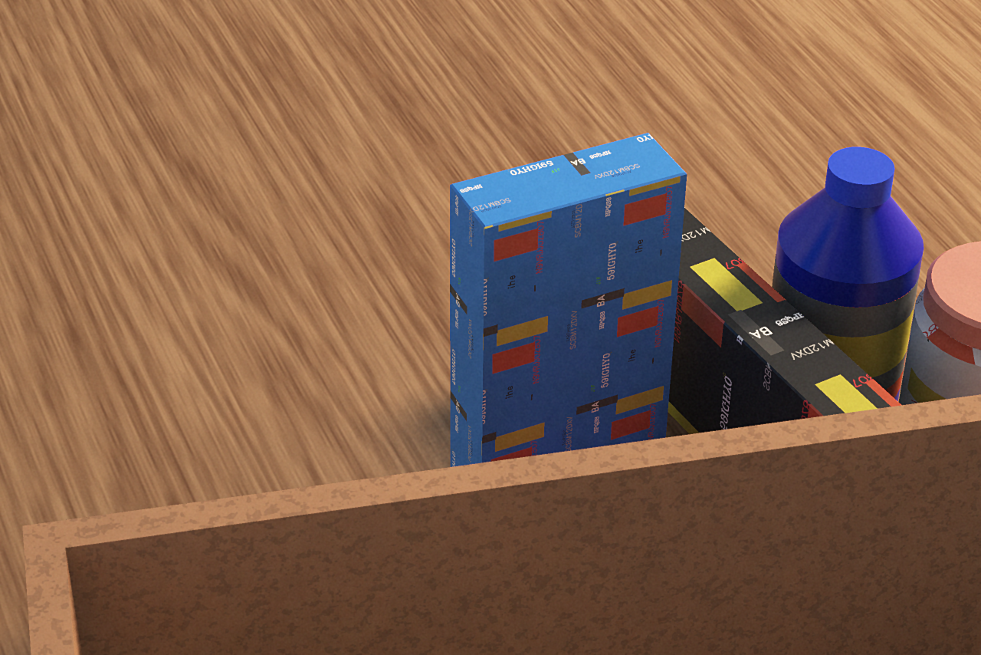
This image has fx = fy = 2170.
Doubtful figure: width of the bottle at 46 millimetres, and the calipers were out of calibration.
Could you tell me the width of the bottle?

66 millimetres.

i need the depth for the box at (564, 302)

935 millimetres.

